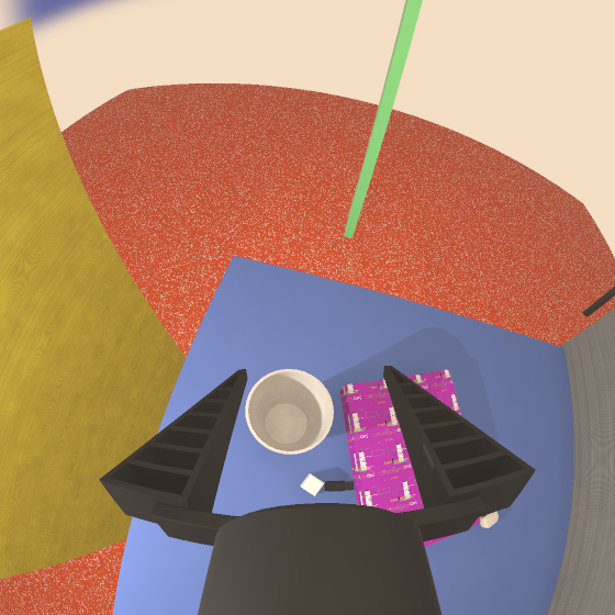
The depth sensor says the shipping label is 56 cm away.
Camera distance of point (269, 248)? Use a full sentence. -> The distance from the camera to point (269, 248) is 168 cm.
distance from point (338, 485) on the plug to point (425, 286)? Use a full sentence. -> The 3D distance between point (338, 485) on the plug and point (425, 286) comes to 157 cm.
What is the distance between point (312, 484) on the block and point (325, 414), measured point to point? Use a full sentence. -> A straight line from point (312, 484) on the block to point (325, 414) would be 10 cm long.
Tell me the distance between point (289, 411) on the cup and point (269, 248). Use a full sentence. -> The distance from point (289, 411) on the cup to point (269, 248) is 142 cm.
